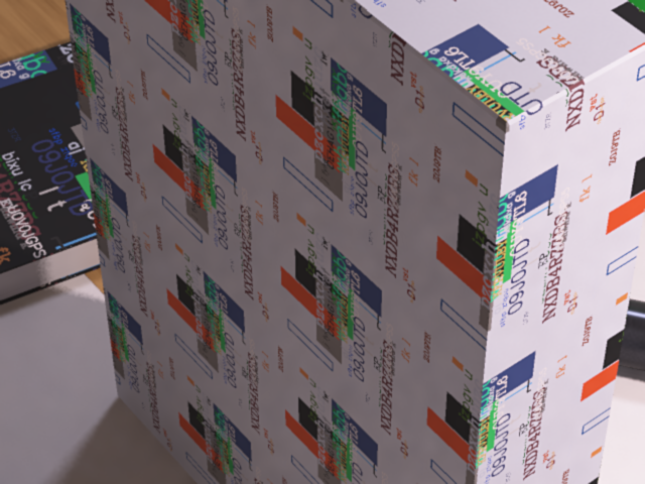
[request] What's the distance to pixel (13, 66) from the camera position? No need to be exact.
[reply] ~83 cm
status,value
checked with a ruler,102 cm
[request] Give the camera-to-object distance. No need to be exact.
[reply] 102 cm
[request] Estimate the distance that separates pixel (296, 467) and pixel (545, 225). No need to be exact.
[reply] ~23 cm
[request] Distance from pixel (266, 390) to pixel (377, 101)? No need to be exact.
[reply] ~21 cm
